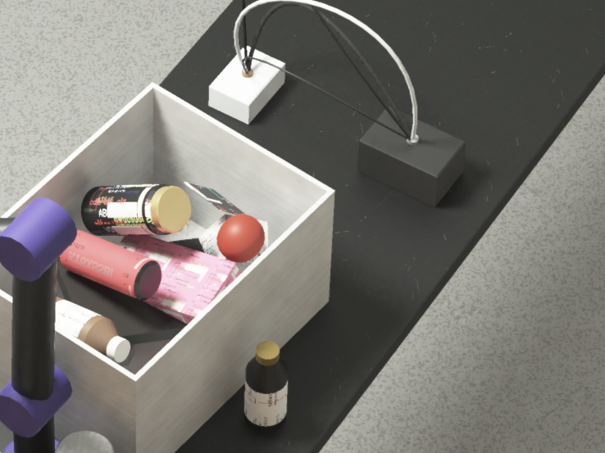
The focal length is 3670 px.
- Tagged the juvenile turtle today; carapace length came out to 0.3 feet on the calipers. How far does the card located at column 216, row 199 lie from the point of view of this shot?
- 15.6 feet.
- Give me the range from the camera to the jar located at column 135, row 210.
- 15.4 feet.
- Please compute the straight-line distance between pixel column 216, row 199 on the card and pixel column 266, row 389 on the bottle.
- 0.9 feet.
